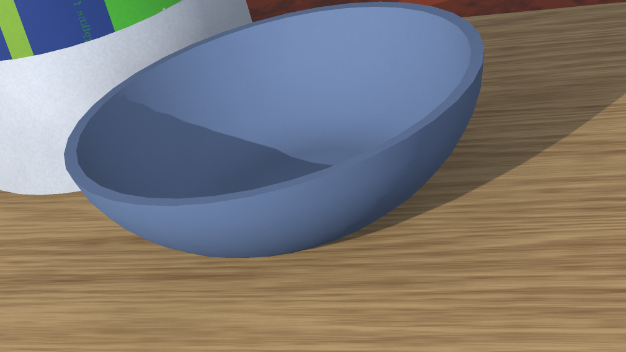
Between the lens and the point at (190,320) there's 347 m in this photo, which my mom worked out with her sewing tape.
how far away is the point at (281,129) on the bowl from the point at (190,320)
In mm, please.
77mm
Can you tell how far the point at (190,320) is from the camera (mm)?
It looks closer to 347mm, so I'd double-check that 347 m.
